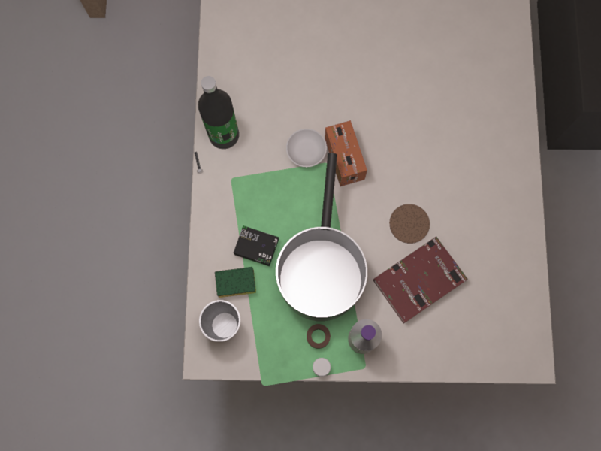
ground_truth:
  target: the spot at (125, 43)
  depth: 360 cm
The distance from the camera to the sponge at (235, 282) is 234 cm.
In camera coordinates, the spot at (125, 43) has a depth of 360 cm.
